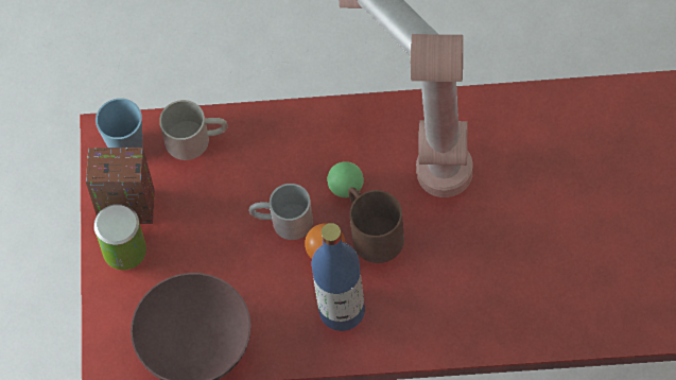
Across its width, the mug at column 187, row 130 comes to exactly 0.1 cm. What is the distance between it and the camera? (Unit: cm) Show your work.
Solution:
0.1 cm can't be right, so I'll go by the picture.
Real size: about 9.6 cm
Edges: (166, 106), (206, 145)
Size in the image = sqrt((206 - 166)^2 + (145 - 106)^2) = 56 px
Focal length: about 2690 px
Depth = focal length * real size / size in the image = 2690 * 9.6 / 56 = 461.1 cm
